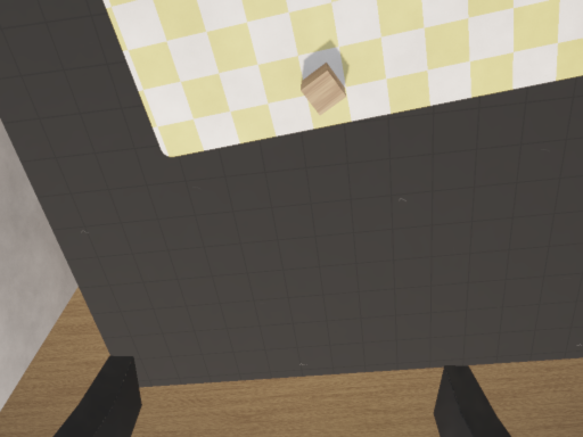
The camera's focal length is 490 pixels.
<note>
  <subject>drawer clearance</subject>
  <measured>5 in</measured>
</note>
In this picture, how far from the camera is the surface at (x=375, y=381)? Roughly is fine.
about 68 in
